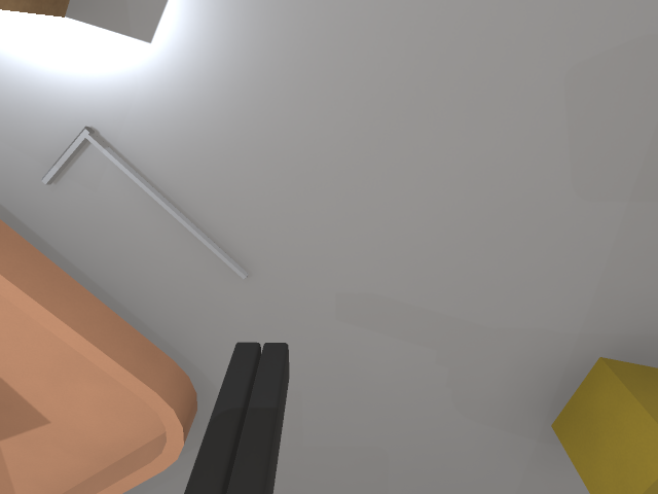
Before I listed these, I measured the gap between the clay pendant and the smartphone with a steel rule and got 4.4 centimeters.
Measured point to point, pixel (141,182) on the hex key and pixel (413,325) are 11.2 centimeters apart.
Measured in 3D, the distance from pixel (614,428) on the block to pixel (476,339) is 5.9 centimeters.
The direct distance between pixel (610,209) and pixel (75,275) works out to 19.2 centimeters.
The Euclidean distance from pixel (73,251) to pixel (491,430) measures 19.3 centimeters.
